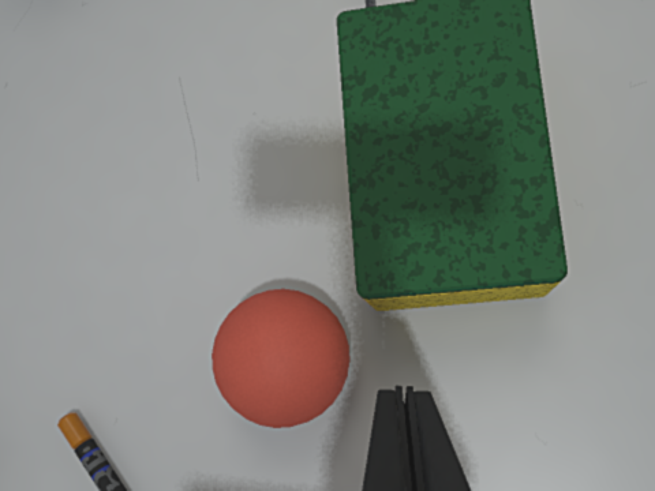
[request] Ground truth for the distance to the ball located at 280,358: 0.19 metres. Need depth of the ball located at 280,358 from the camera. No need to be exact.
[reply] 0.19 metres
